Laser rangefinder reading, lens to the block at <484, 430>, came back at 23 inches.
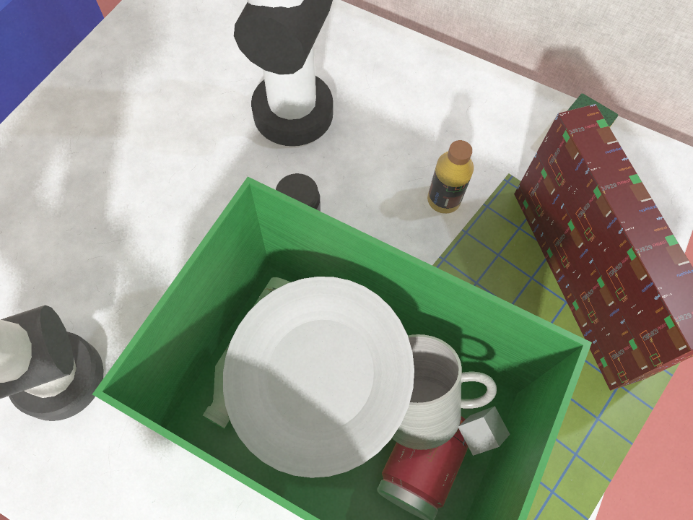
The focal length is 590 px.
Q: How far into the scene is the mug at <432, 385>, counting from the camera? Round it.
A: 25 inches
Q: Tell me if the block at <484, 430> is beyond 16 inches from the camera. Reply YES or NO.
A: YES
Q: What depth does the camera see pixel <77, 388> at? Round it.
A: 26 inches
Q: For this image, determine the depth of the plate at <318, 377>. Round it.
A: 23 inches
